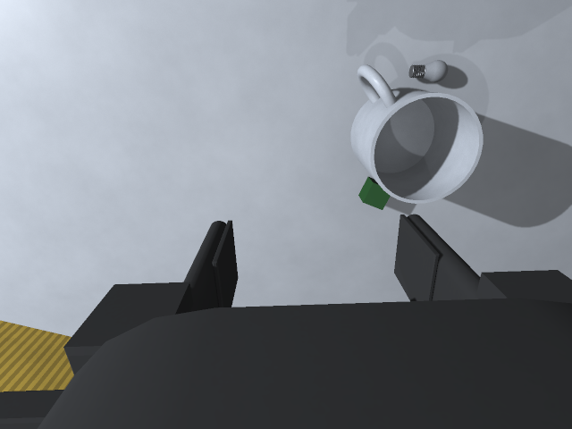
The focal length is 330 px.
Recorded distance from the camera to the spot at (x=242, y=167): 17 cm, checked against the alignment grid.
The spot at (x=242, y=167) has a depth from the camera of 17 cm.
